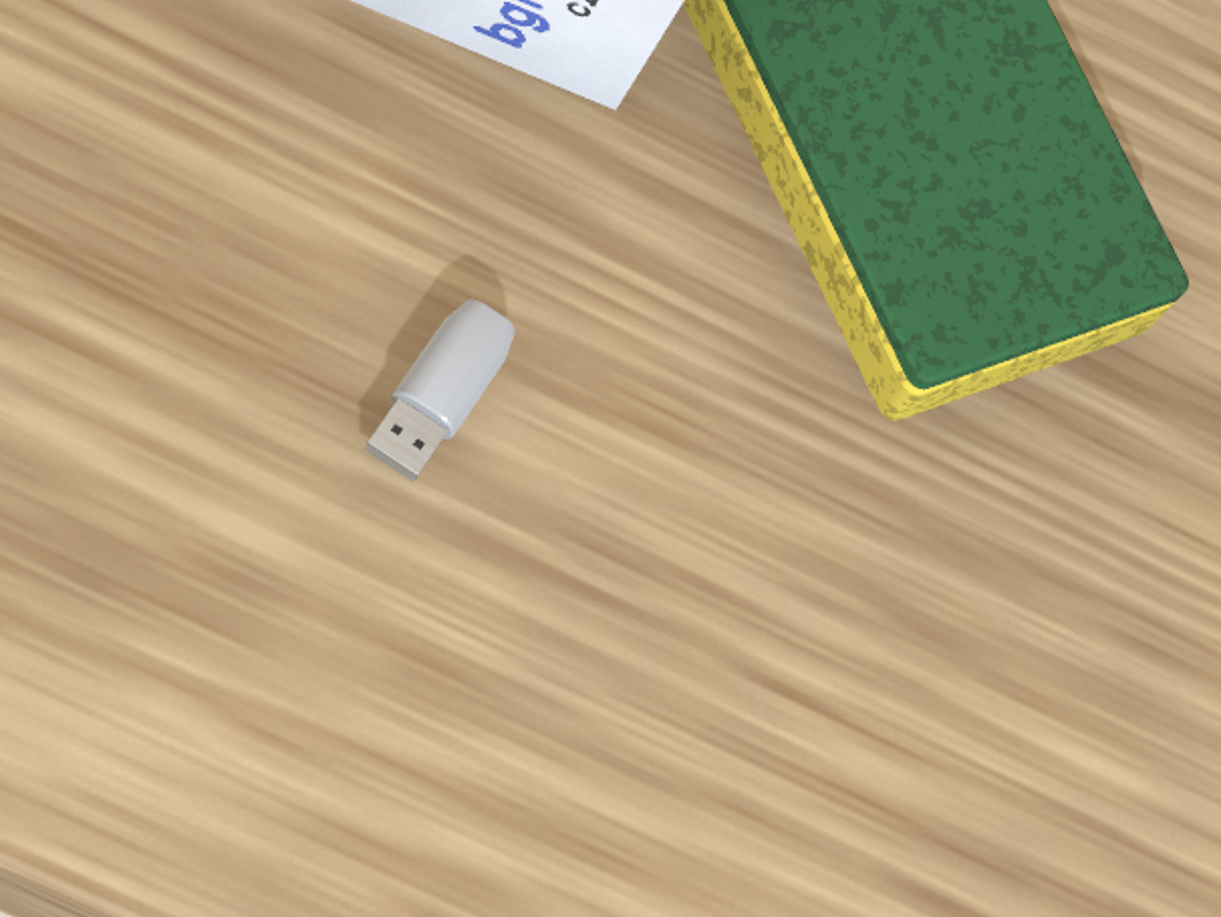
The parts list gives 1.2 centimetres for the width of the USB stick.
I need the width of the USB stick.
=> 1.2 centimetres
